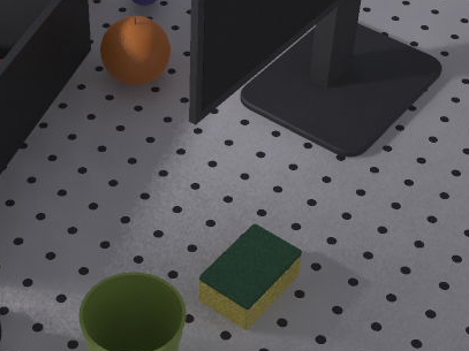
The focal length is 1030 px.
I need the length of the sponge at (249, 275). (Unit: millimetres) Roughly 97 millimeters
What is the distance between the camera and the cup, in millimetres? Roughly 946 millimeters
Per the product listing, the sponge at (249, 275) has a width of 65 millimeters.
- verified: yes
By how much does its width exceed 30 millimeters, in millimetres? 35 millimeters
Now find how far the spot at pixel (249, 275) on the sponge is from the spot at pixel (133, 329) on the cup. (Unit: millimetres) Roughly 124 millimeters
